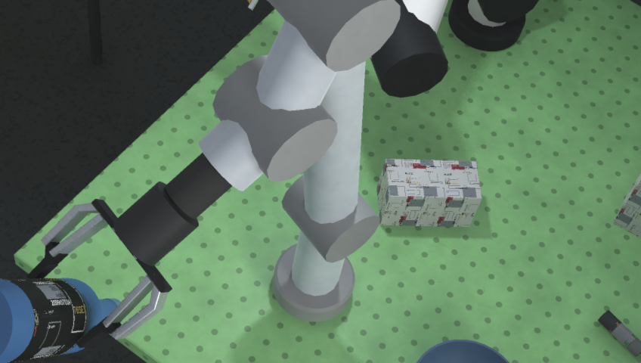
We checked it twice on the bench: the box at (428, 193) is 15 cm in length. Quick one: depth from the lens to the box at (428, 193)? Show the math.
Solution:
Actual size ≈ 15.0 cm (your figure)
Opposite edges: (377, 191), (480, 194)
Apparent size = sqrt((480 - 377)^2 + (194 - 191)^2) = 103 px
Focal length ≈ 1130 px
Depth = focal length * actual size / apparent size = 1130 * 15.0 / 103 = 164.6 cm
